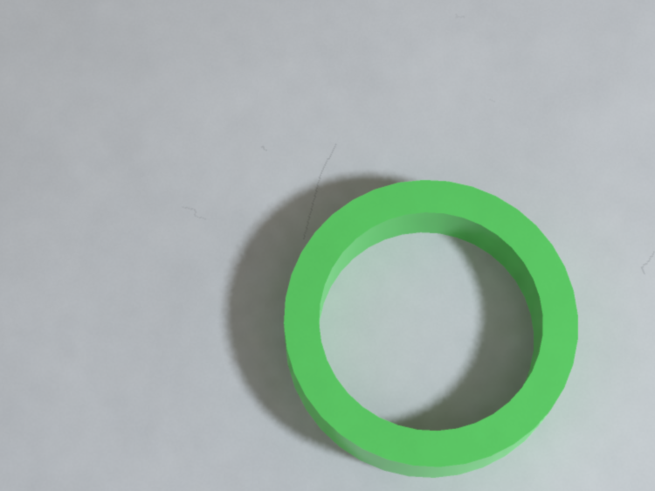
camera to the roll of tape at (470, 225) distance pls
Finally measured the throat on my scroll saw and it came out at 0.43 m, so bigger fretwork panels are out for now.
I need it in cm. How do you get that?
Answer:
True size ≈ 9.9 cm
Opposite edges: (285, 328), (577, 328)
Size in pixels = 577 − 285 = 292 px
Focal length ≈ 1620 px
Depth = focal length × true size / size in pixels = 1620 × 9.9 / 292 = 54.9 cm
